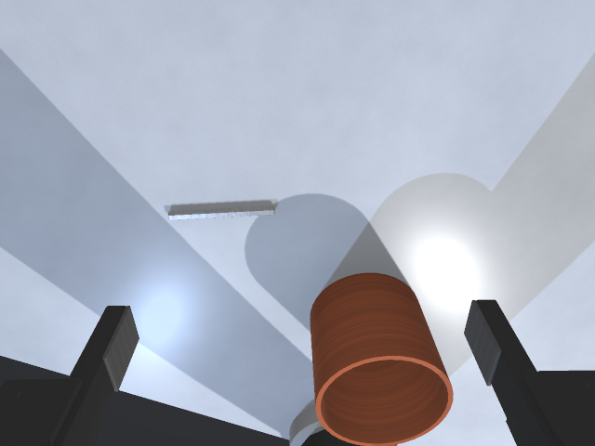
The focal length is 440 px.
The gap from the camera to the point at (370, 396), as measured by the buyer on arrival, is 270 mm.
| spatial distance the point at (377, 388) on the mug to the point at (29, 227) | 226 mm. |
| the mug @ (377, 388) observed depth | 274 mm. |
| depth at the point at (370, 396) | 270 mm. |
